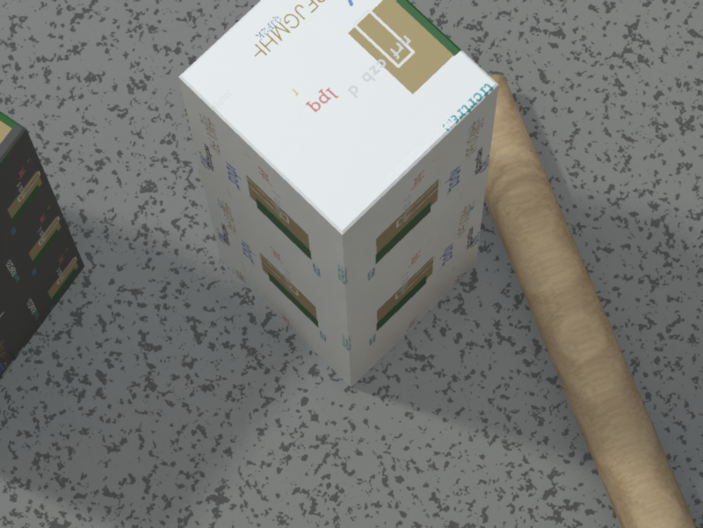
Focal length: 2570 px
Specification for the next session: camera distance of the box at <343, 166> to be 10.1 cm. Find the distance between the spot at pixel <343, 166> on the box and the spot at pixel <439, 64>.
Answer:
Approx. 4.3 cm
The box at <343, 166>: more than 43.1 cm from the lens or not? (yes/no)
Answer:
Yes
